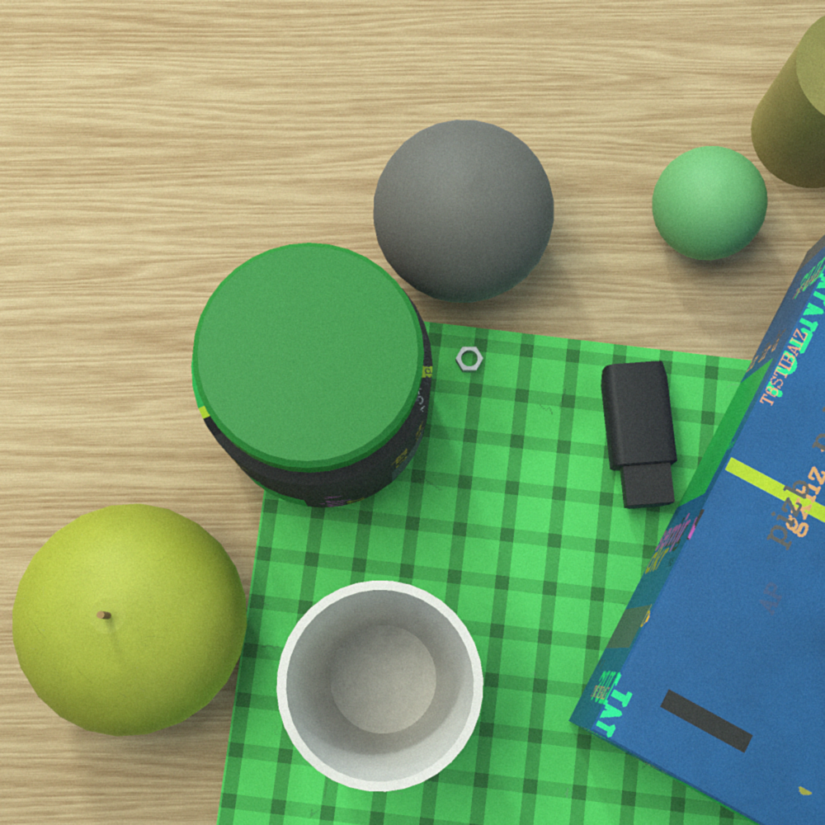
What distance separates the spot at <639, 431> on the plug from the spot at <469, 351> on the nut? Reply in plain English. A string stretched from the spot at <639, 431> on the plug to the spot at <469, 351> on the nut would measure 0.076m.
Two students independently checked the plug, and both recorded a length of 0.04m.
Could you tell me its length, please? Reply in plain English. The true length of the plug, not its pixel size, is 0.04m.
